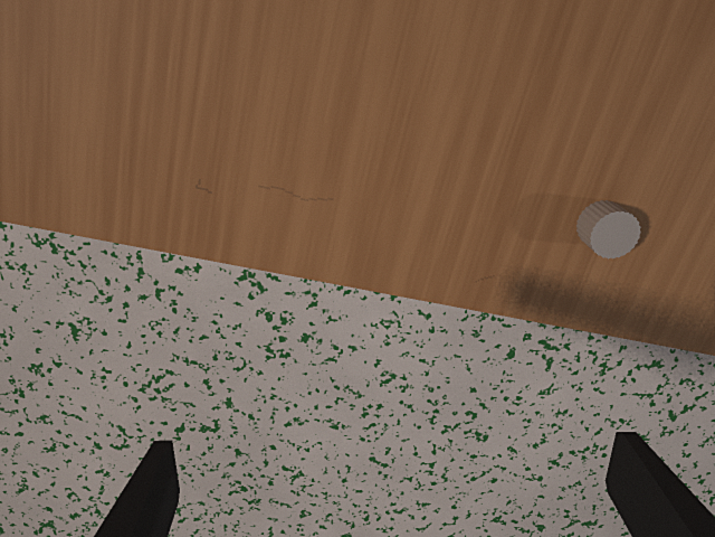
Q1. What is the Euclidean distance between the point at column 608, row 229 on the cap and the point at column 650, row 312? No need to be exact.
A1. roughly 2 inches

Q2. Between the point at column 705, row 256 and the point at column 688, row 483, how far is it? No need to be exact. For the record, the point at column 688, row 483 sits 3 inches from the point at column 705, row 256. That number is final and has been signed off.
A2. From what you told me, 3 inches.

